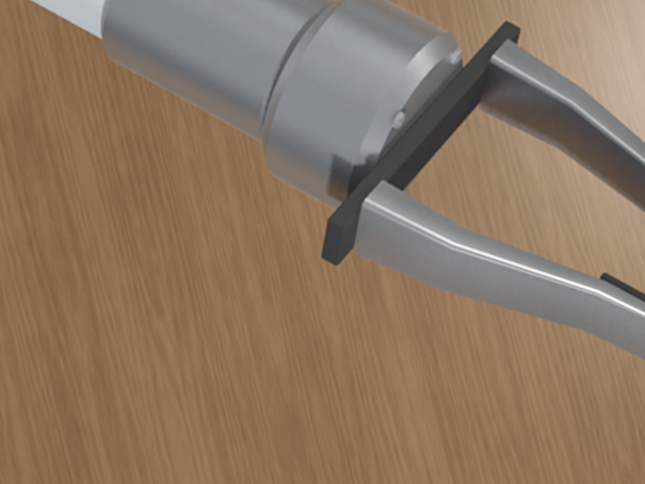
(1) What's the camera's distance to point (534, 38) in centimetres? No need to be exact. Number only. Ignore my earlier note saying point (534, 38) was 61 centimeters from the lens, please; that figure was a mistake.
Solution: 100
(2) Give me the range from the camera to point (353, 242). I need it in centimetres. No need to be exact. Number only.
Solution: 69
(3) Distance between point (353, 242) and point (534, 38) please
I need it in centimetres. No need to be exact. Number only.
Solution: 34
